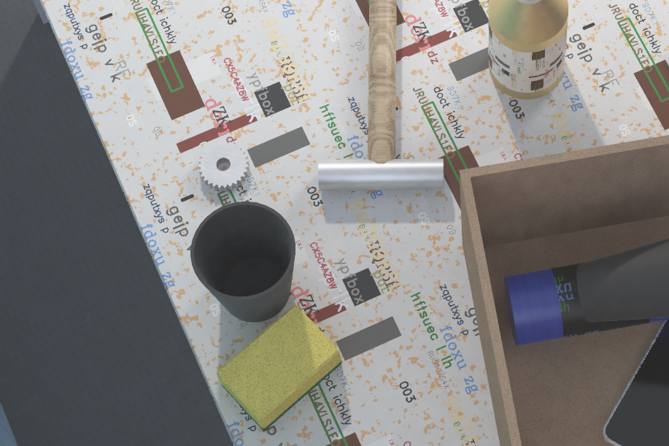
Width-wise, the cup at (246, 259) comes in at 0.1 metres.
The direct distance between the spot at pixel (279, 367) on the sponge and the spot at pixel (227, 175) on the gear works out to 0.2 metres.
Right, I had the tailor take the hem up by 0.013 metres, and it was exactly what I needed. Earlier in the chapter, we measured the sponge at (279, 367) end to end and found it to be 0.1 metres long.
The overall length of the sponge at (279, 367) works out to 0.1 metres.
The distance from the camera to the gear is 2 metres.
